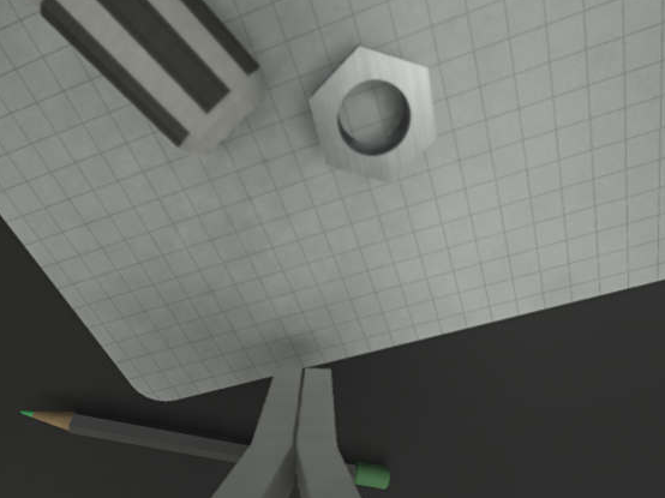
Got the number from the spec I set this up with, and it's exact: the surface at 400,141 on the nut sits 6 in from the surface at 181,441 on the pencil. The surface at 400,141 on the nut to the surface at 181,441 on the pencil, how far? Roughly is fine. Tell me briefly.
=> I'll go with the given 6 in.
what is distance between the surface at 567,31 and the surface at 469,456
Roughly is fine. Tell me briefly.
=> It comes to 7 in.
